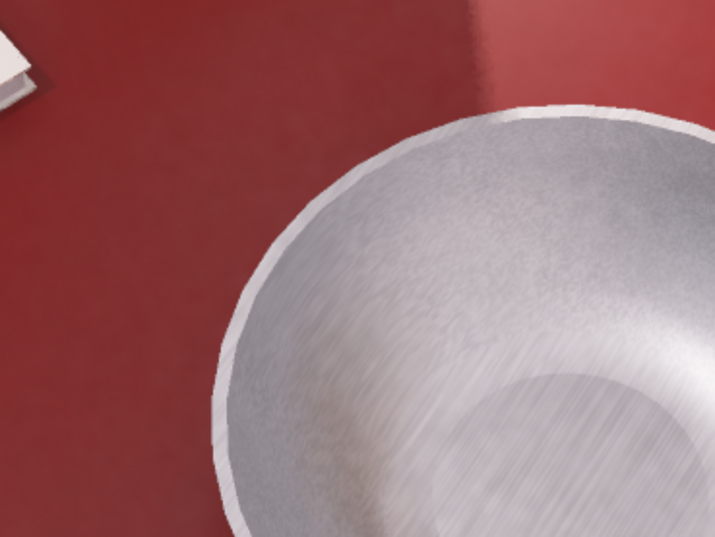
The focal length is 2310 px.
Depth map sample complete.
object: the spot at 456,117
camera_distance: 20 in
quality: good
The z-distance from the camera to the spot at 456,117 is 20 in.
